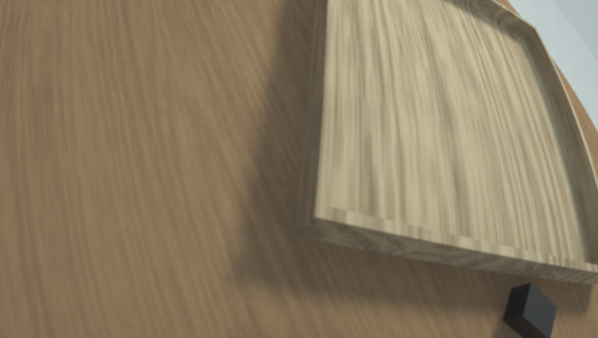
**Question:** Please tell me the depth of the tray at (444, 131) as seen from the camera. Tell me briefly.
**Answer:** Its depth is about 6.4 inches.

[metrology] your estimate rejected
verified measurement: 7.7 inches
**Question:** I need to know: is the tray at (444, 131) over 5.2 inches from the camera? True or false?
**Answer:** True.

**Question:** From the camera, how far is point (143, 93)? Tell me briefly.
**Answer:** It's 5.8 inches away.

